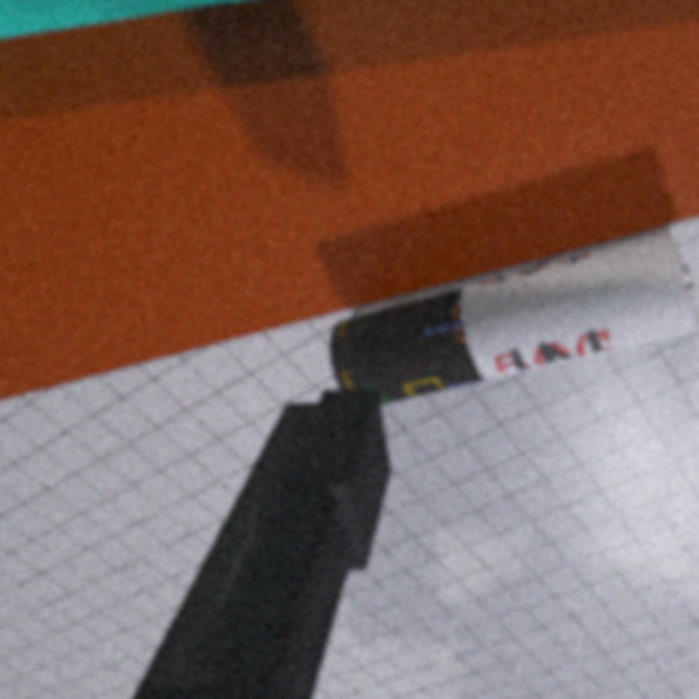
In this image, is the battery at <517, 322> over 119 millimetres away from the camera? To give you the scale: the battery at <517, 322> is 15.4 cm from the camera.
Yes.
